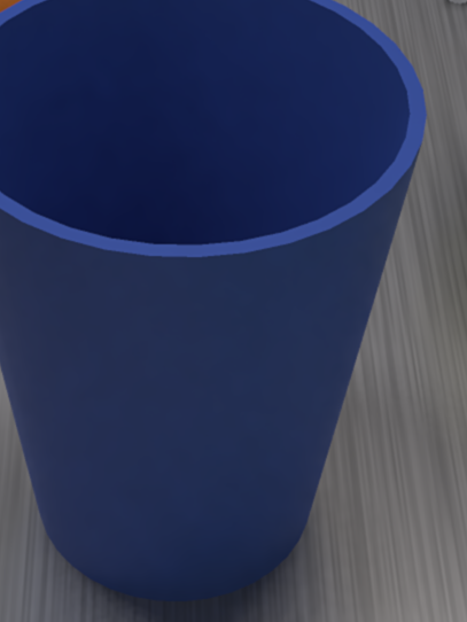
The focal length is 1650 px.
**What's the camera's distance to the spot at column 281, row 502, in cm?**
34 cm

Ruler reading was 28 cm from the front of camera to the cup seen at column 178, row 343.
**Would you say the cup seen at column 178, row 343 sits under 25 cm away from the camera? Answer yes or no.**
no

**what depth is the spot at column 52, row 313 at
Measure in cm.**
28 cm

